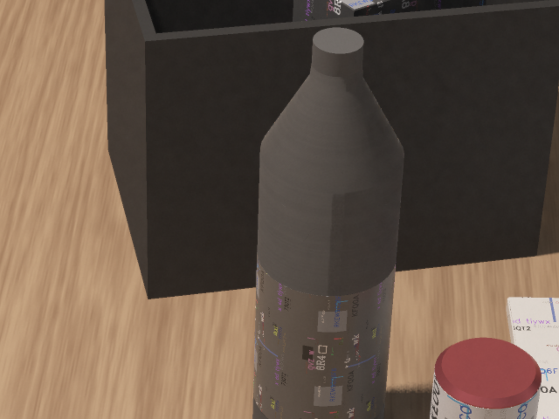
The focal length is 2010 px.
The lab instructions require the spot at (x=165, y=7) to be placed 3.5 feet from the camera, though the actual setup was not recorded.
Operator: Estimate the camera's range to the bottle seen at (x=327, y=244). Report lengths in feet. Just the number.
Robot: 4
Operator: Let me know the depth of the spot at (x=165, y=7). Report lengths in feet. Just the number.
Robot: 5.1
